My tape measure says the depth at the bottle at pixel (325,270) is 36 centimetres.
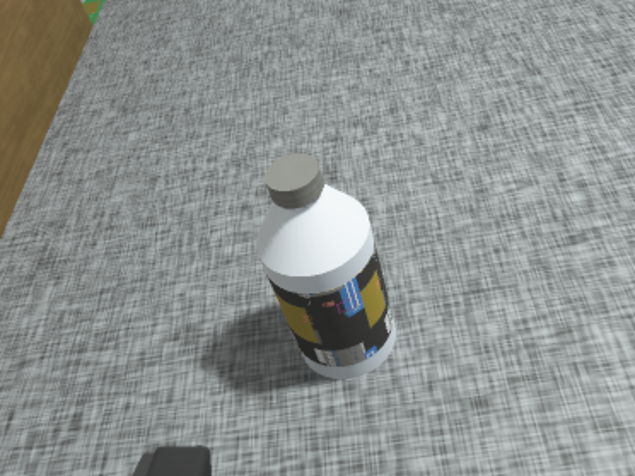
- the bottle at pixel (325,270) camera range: 36 centimetres
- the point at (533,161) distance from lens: 53.6 centimetres
